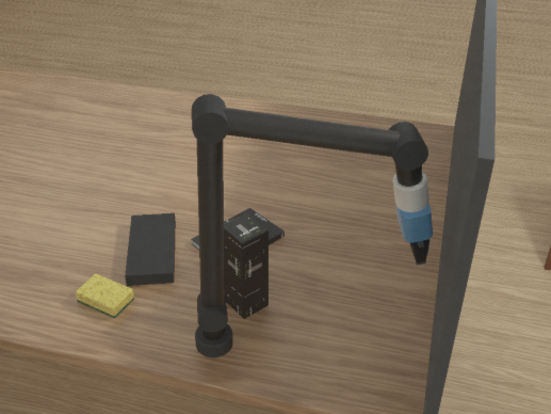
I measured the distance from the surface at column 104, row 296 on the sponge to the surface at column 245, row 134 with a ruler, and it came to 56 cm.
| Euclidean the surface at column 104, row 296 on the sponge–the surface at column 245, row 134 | 56 cm |
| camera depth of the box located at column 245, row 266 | 134.9 cm |
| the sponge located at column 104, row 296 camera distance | 144 cm |
